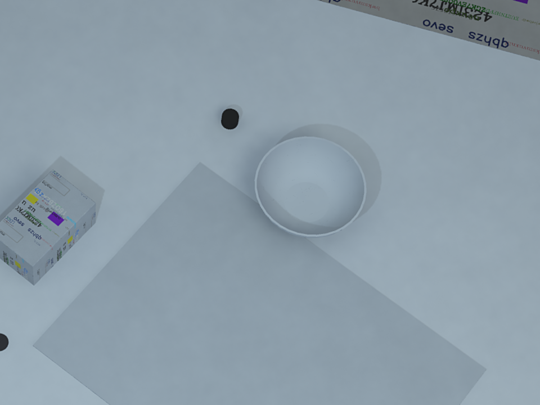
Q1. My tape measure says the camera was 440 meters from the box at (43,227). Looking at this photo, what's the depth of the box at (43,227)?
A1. That 440 meters doesn't fit this picture. I'd estimate 2.42 meters.

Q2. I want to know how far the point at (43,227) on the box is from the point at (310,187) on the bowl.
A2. approx. 0.39 meters

